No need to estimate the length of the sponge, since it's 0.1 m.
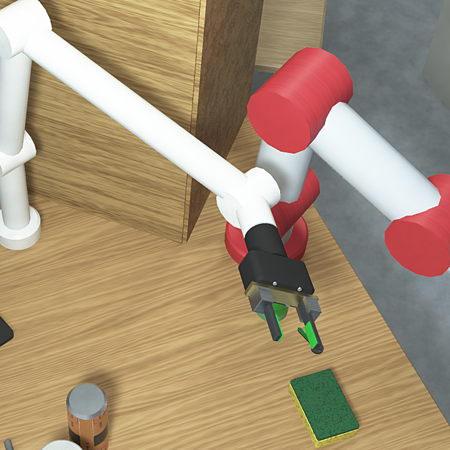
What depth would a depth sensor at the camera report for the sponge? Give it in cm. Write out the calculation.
Real size ≈ 10.0 cm, as given
Edges: (308, 375), (339, 441)
Size in pixels = √((339 - 308)² + (441 - 375)²) = 73 px
Focal length ≈ 1020 px
Distance from the camera = focal length · real size / size in pixels = 1020 · 10.0 / 73 = 139.7 cm
